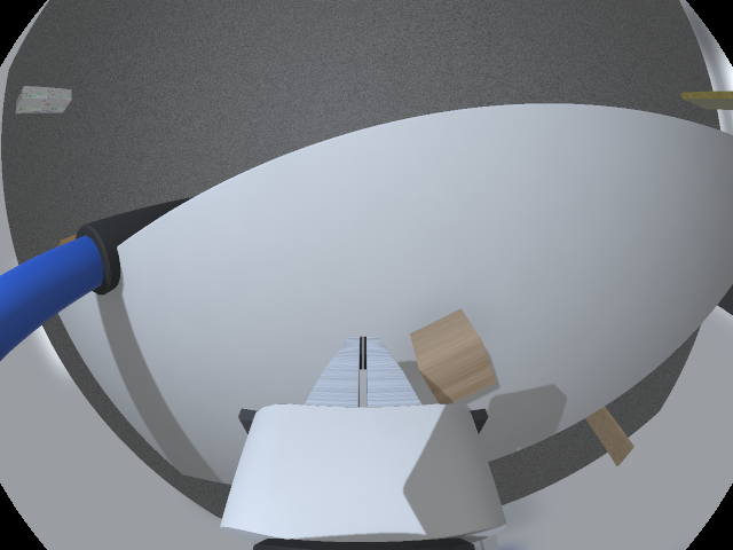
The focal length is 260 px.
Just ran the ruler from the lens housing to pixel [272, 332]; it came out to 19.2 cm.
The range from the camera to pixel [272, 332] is 19.2 cm.
